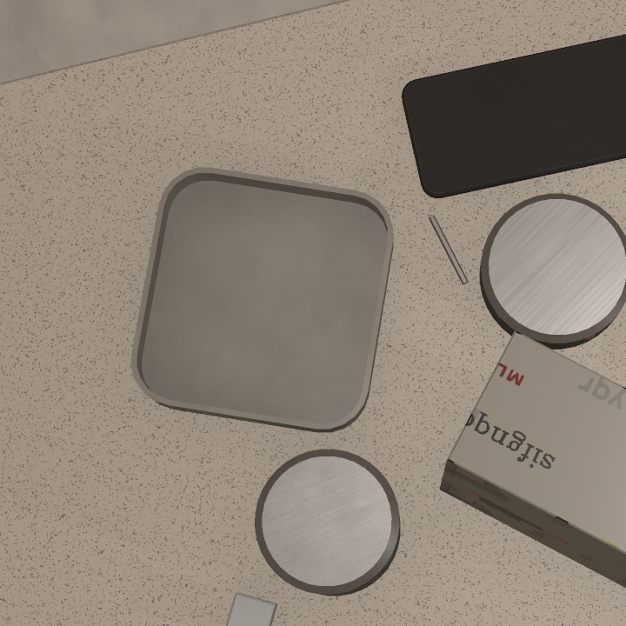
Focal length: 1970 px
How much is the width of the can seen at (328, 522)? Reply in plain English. The can seen at (328, 522) has a width of 73 mm.
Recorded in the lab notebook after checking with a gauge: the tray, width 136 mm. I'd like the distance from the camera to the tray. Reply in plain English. The camera sees the tray at a depth of 1128 mm.
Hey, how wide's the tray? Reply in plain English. The span of the tray from edge to edge is 136 mm.
